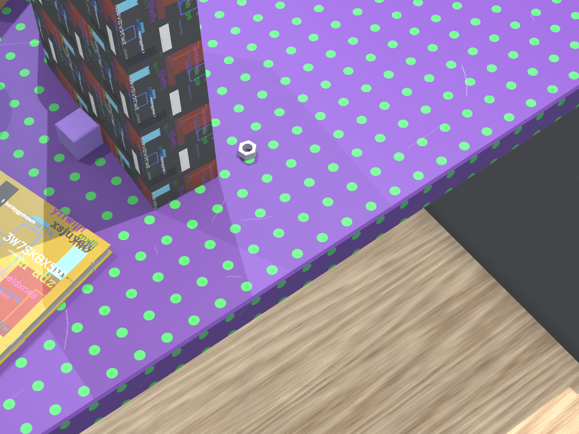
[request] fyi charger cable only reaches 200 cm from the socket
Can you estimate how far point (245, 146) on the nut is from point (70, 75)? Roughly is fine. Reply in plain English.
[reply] Roughly 15 cm in a straight line.
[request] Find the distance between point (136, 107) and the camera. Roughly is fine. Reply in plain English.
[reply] Roughly 93 cm from the viewpoint.
